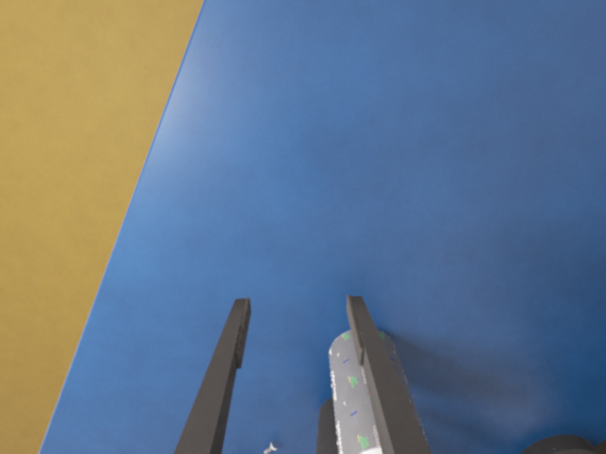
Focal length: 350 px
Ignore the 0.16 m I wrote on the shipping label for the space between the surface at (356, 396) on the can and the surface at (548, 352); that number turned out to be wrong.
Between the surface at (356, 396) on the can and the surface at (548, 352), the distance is 0.22 m.
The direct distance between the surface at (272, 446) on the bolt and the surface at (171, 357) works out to 0.16 m.
